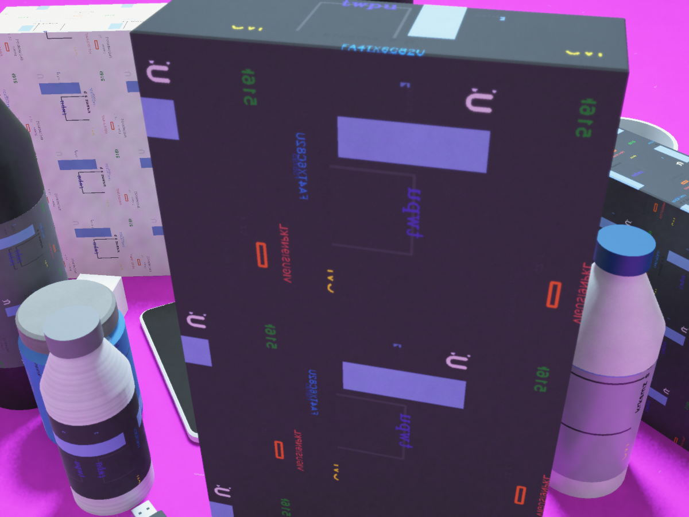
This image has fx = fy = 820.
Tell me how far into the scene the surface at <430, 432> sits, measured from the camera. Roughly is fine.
About 40 cm.
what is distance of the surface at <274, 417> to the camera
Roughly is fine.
42 cm from the camera.
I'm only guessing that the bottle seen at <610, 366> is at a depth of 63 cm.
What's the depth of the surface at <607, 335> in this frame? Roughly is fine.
About 44 cm.
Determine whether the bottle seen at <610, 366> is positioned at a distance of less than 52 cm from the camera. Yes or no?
yes
